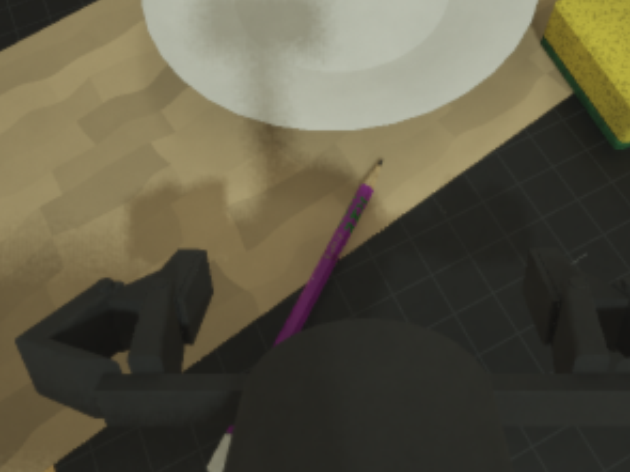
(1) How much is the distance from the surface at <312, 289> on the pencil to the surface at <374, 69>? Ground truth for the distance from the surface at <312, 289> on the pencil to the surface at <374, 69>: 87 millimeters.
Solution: 87 millimeters
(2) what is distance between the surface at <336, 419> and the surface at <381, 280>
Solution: 109 millimeters
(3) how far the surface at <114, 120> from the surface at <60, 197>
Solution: 34 millimeters
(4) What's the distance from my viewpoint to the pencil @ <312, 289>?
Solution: 171 millimeters
